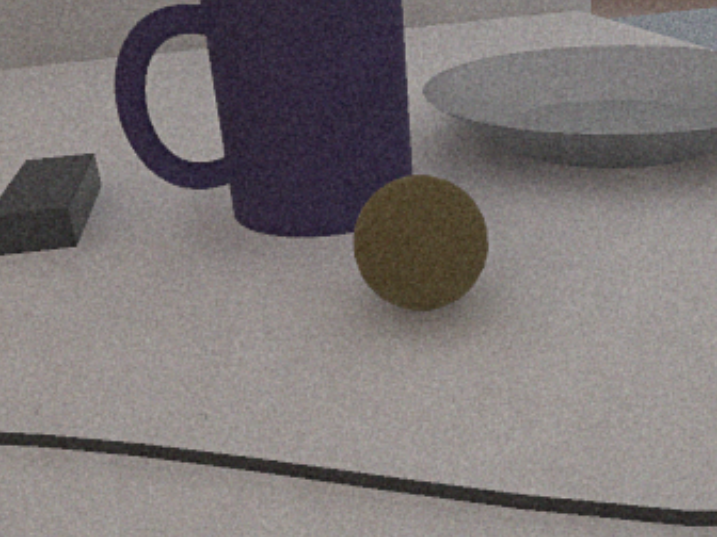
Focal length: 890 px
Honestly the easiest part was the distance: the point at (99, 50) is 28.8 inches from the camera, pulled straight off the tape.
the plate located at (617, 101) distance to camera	19.1 inches
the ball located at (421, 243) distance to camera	10.1 inches
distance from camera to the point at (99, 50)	28.8 inches
